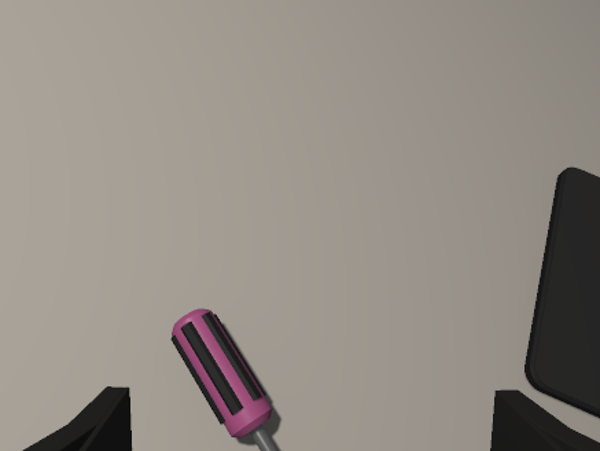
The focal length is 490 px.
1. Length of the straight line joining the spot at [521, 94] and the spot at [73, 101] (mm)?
It's about 314 mm.
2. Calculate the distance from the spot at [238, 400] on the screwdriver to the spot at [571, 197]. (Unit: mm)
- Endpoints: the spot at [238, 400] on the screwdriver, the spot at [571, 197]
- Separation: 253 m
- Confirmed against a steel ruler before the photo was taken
About 253 mm, going by the photo. Is 253 m a typo?
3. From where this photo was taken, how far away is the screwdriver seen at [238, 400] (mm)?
Estimated at 218 mm.
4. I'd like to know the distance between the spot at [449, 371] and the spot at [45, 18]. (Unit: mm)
approx 340 mm
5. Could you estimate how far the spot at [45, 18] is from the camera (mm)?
Estimated at 331 mm.
